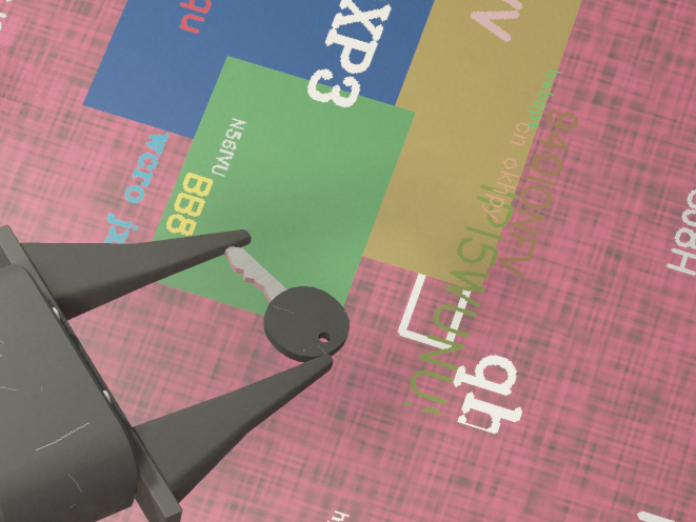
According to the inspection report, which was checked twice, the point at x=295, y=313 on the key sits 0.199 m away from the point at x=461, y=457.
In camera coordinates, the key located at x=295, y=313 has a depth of 0.831 m.
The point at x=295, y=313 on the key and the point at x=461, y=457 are 0.199 m apart.
